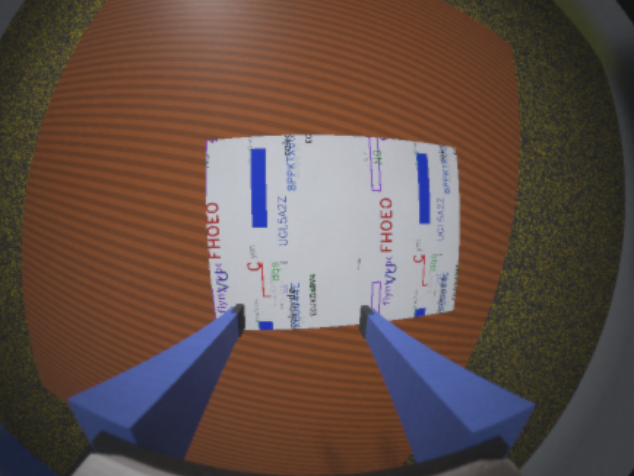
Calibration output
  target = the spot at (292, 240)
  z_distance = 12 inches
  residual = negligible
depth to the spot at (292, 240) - 12 inches
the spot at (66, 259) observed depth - 10.2 inches
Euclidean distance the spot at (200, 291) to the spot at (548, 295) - 105.3 inches
